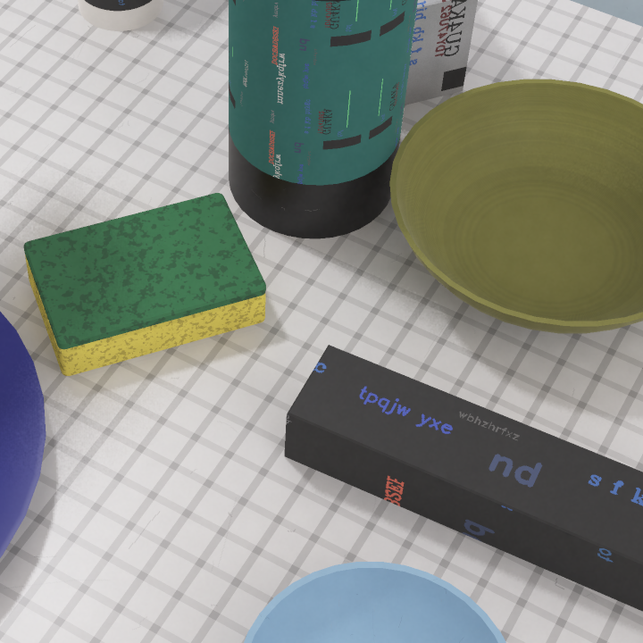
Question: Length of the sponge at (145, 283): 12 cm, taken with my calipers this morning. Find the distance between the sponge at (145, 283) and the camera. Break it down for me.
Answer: Real span = 12.0 cm, as given
Endpoints: (40, 311), (250, 252)
Span in pixels = √((250 - 40)² + (311 - 252)²) = 218 px
Focal length ≈ 1510 px
Distance from the camera = focal length × real span / span in pixels = 1510 × 12.0 / 218 = 83.1 cm
